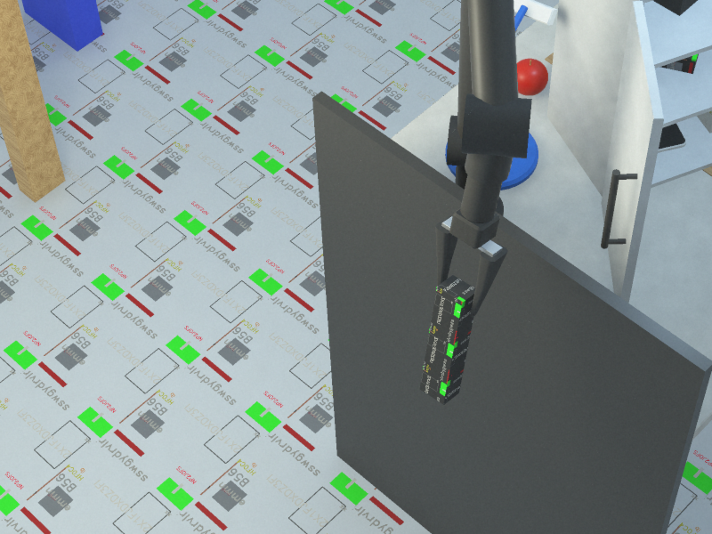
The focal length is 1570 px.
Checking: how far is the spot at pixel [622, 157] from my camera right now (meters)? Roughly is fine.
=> The camera is 2.3 m from the spot at pixel [622, 157].
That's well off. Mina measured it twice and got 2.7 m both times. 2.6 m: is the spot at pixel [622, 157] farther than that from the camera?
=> Yes.
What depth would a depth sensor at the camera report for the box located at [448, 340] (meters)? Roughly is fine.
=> That's 2.6 m.
